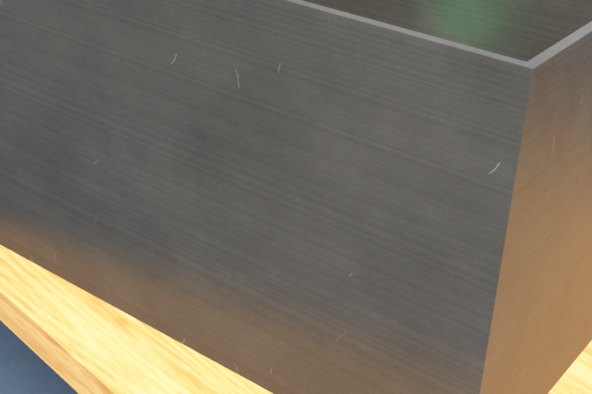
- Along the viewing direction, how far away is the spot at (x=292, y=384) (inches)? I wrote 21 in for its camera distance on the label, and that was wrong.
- 20.2 in.
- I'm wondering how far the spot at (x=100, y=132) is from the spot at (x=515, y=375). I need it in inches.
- 10 in.
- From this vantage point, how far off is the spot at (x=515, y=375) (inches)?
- 18.5 in.
